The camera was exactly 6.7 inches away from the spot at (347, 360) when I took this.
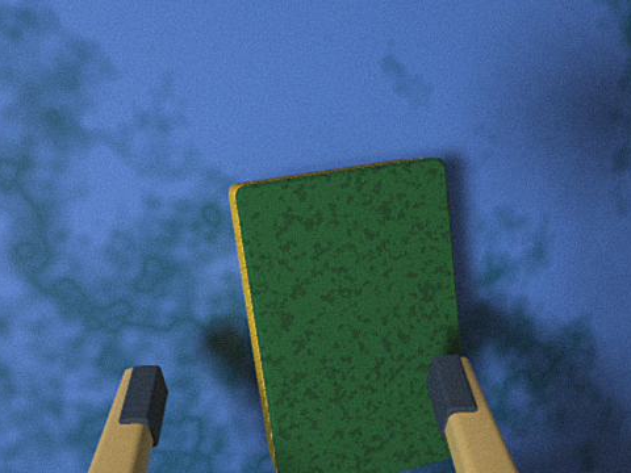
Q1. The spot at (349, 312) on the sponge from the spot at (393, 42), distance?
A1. About 4.1 inches.

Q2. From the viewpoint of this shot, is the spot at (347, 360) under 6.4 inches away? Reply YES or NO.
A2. NO.

